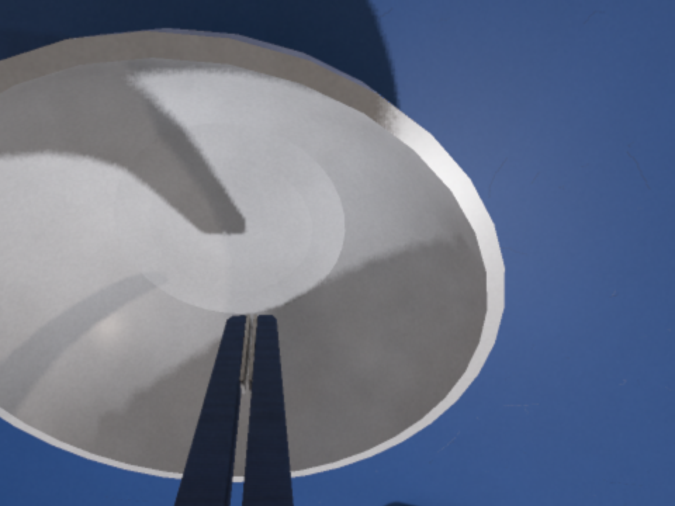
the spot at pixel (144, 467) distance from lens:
112 mm
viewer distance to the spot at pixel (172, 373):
127 mm
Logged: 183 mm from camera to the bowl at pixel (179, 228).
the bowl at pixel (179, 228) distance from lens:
183 mm
